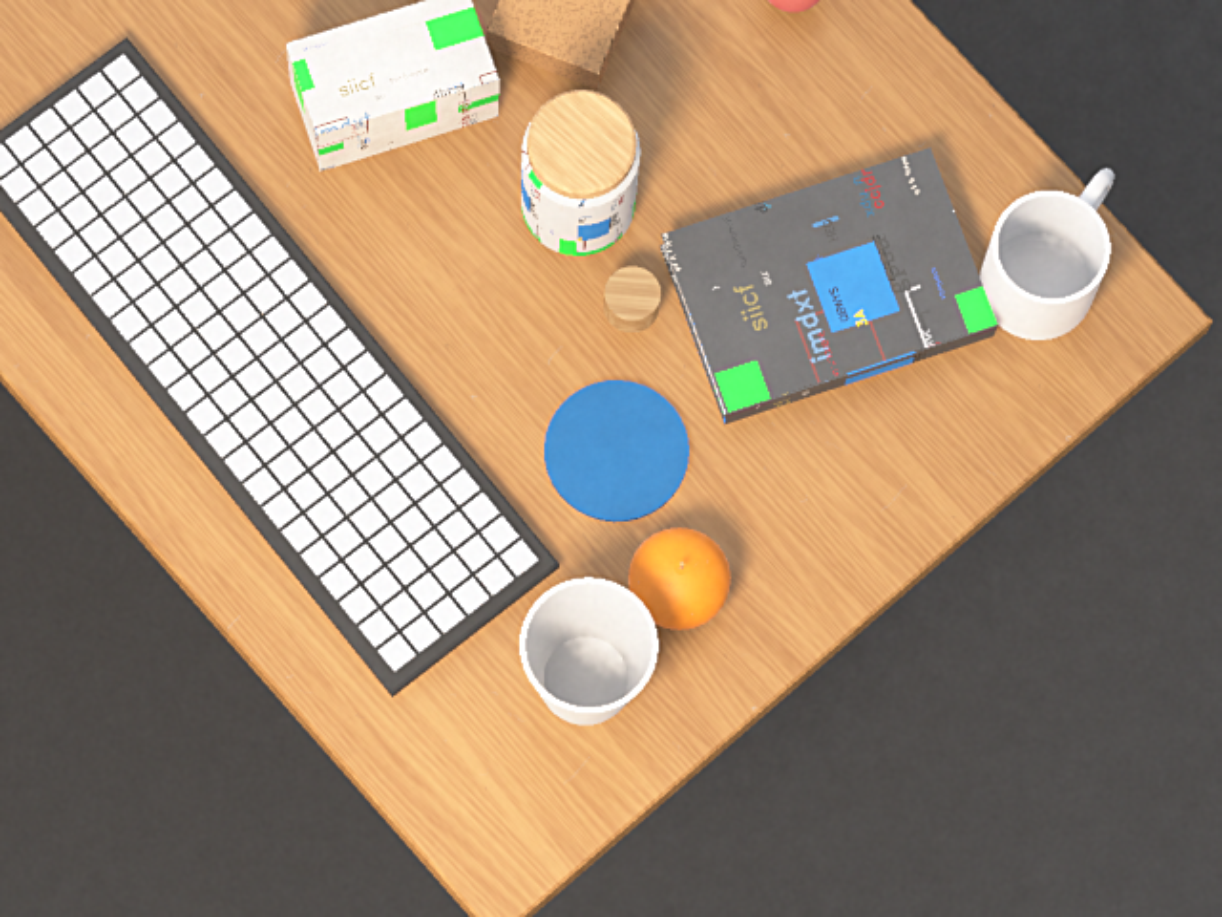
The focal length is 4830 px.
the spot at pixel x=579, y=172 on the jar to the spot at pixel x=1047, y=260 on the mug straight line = 0.32 metres
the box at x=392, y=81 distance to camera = 2.96 metres
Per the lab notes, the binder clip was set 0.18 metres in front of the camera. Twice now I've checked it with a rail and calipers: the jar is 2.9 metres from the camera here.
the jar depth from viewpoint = 2.9 metres
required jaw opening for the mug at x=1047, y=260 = 0.07 metres
